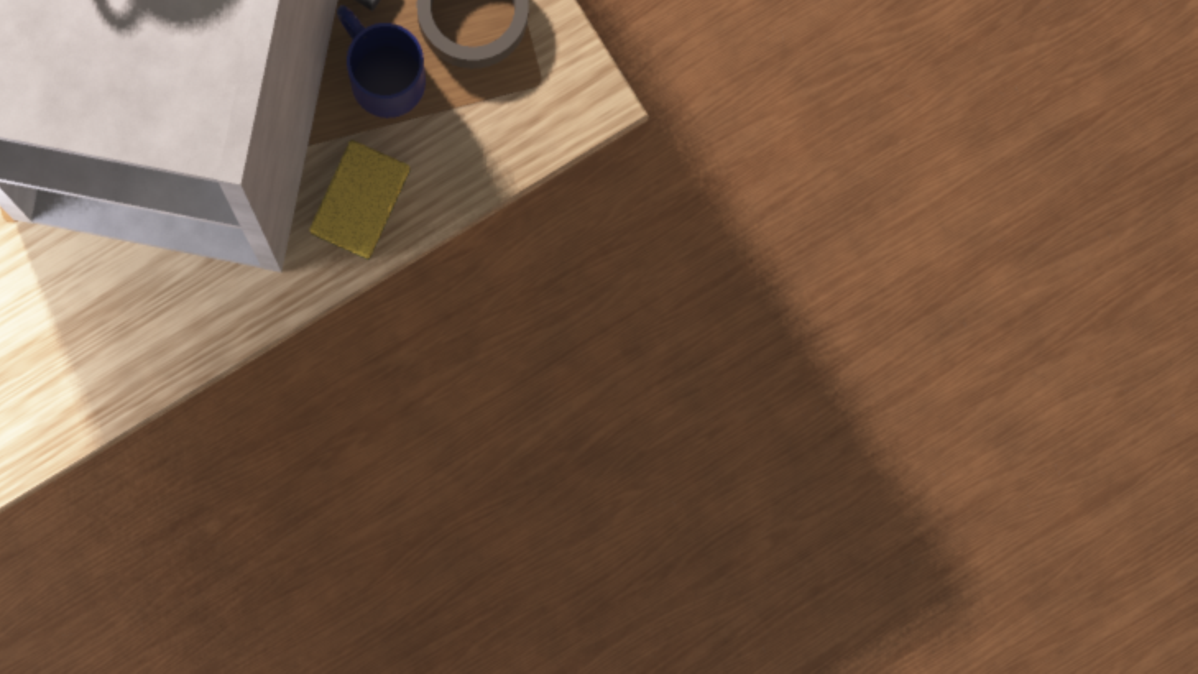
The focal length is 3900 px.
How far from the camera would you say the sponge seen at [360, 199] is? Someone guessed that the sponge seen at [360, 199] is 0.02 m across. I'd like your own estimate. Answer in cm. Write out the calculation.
Actual size ≈ 6.0 cm
Endpoints: (329, 185), (390, 213)
Apparent size = √((390 - 329)² + (213 - 185)²) = 67 px
Distance from the camera = focal length × actual size / apparent size = 3900 × 6.0 / 67 = 349.3 cm
